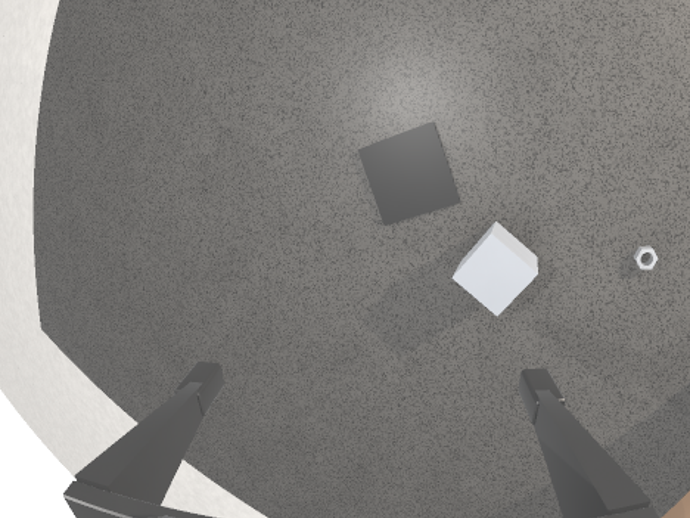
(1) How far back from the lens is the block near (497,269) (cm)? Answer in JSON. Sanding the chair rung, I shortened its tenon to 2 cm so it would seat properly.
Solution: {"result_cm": 33.3}
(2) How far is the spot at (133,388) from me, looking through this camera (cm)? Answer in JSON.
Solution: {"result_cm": 71.4}
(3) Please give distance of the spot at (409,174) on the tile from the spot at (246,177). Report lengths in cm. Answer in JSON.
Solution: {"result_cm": 19.1}
